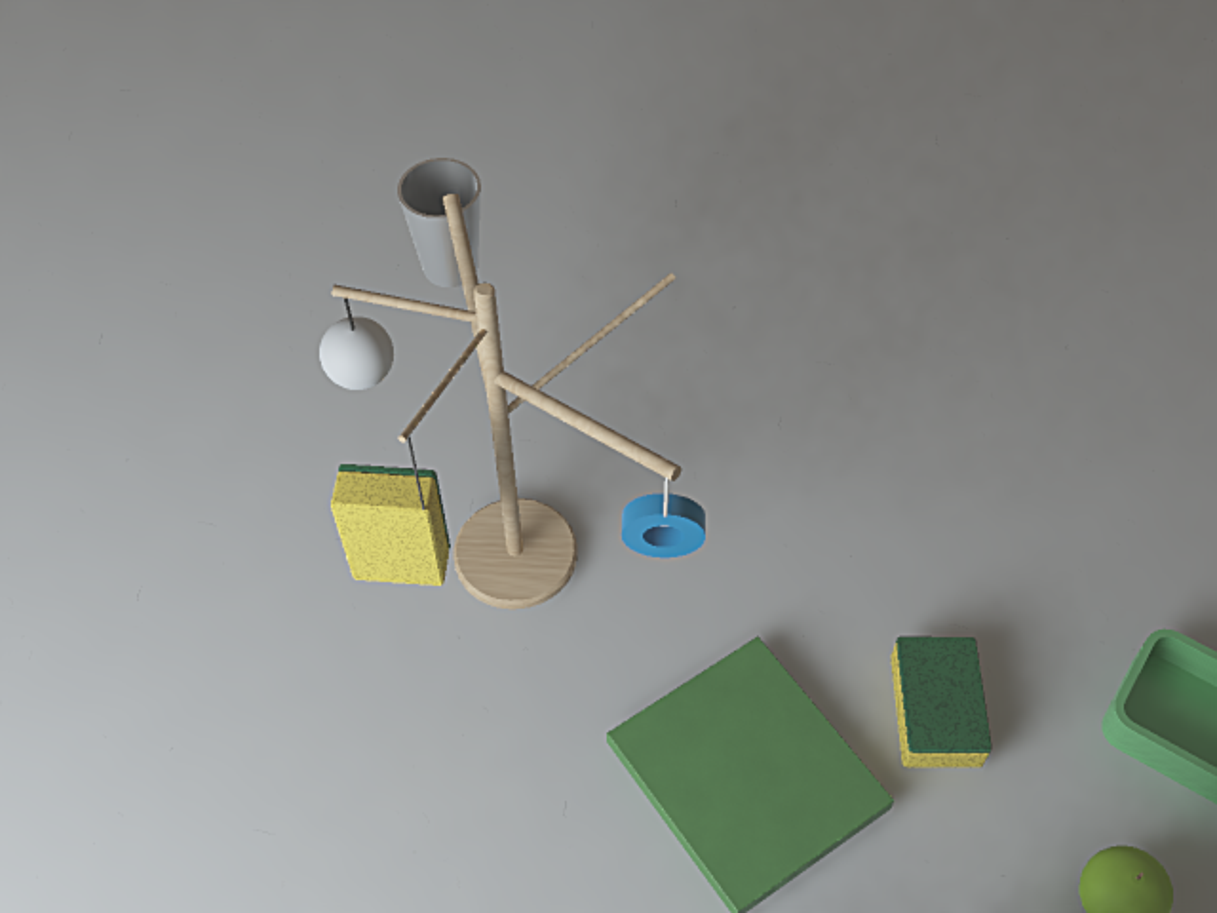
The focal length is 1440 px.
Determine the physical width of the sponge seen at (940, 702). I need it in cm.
Just about 7.5 centimetres.
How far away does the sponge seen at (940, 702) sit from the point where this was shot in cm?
It's about 123.2 centimetres away.
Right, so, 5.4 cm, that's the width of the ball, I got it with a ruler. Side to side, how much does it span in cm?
5.4 centimetres
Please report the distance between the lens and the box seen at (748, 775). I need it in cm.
Depth: 121.2 centimetres.
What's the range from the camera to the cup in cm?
120.6 centimetres.
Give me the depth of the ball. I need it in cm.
That's 108.4 centimetres.
